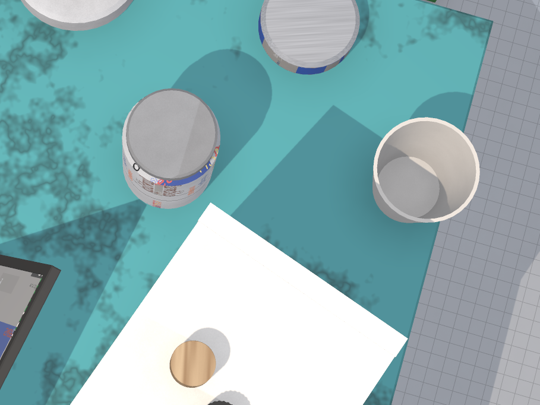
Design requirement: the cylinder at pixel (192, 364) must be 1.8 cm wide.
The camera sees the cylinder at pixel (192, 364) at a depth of 112.8 cm.
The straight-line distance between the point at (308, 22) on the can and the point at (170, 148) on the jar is 21.3 cm.
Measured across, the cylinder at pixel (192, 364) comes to 3 cm.
